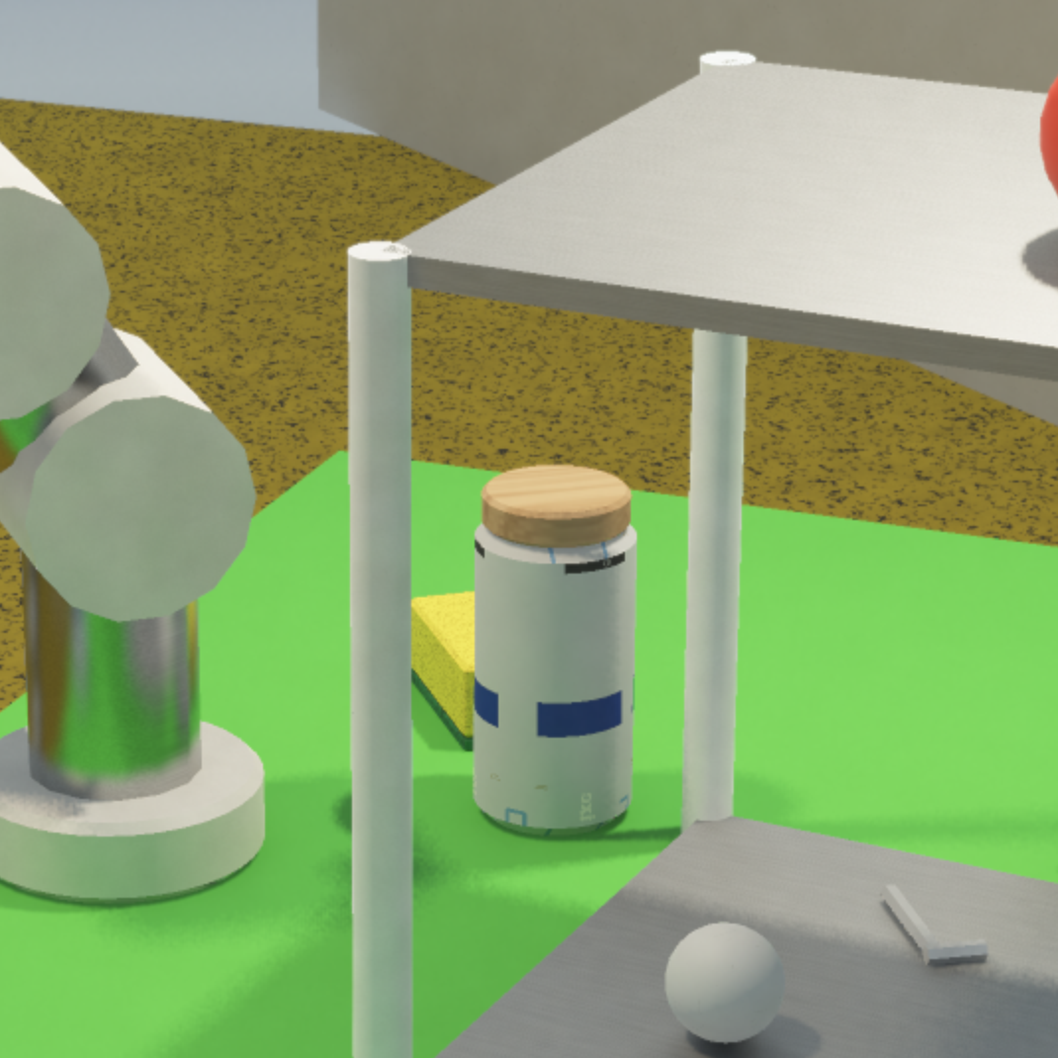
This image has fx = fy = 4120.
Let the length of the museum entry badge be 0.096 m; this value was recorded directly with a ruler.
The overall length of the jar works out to 0.15 m.
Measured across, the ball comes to 0.04 m.
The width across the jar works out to 0.06 m.
